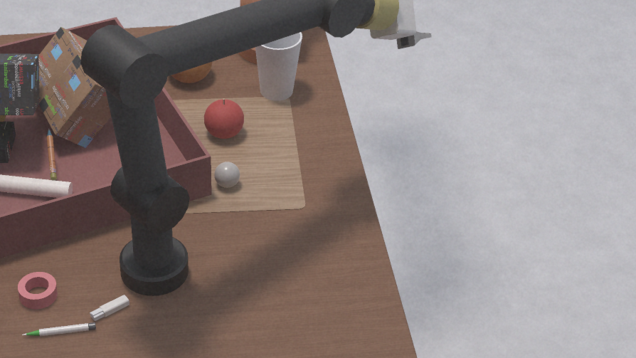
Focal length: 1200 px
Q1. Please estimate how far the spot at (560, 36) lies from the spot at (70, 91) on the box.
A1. Around 220 centimetres.

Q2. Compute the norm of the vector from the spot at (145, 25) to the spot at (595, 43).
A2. Around 137 centimetres.

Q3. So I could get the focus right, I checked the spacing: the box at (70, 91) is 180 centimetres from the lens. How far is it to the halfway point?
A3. 90 centimetres.

